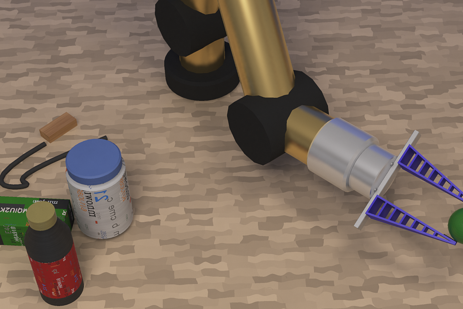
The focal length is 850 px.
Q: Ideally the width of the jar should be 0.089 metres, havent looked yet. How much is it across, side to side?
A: About 0.068 metres across.
